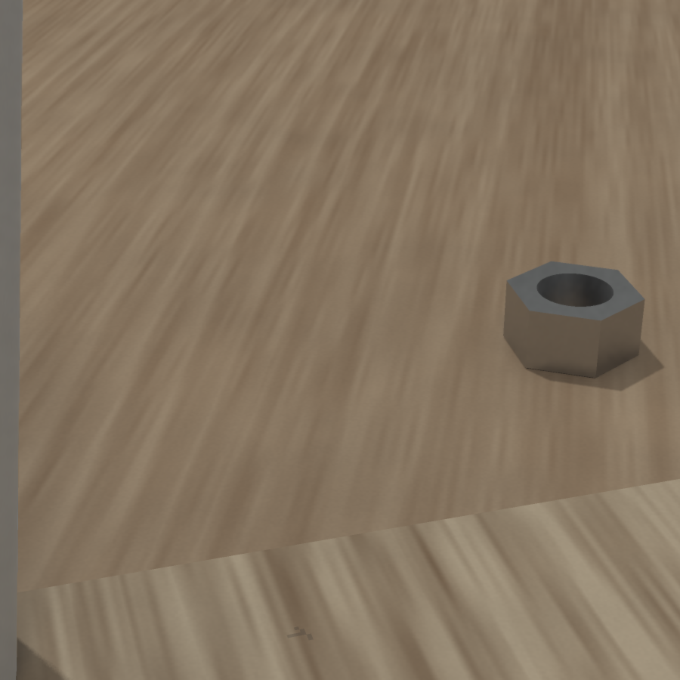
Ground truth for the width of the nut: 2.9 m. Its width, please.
I think there's been a mix-up: it looks like 2.9 centimetres, not 2.9 m.
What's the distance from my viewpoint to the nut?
29.4 centimetres.
